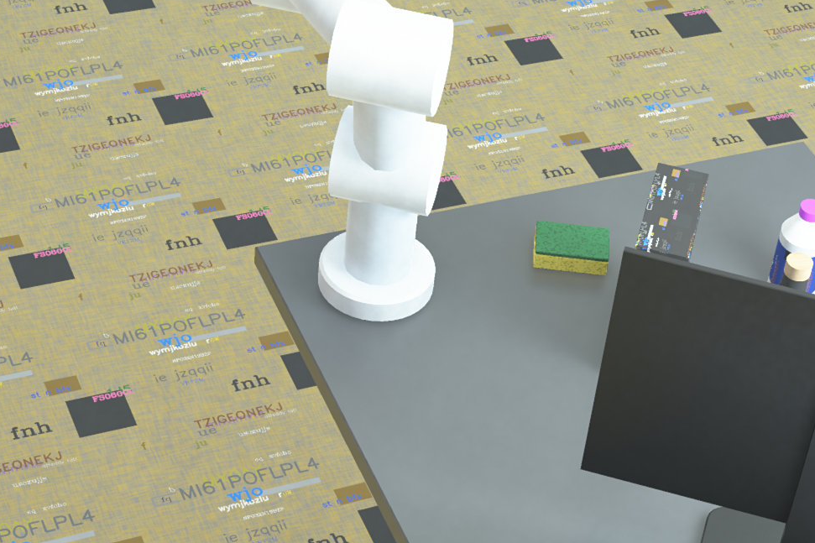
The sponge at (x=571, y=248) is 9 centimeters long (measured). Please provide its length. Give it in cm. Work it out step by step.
Actual size ≈ 9.0 cm (given)
There's nothing to calculate: the length is 9.0 cm.
